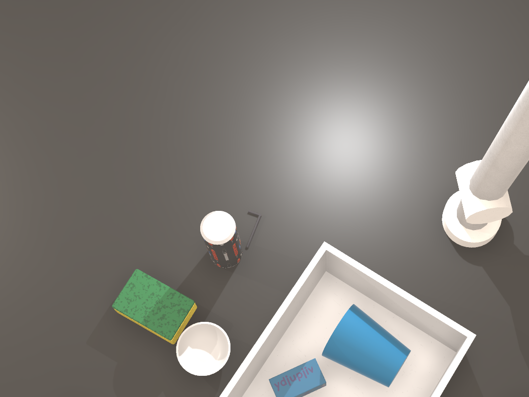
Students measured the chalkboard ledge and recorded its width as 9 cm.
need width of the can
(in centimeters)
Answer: Looks like 5 cm.
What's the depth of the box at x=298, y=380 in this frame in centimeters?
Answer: Somewhere near 137 cm.
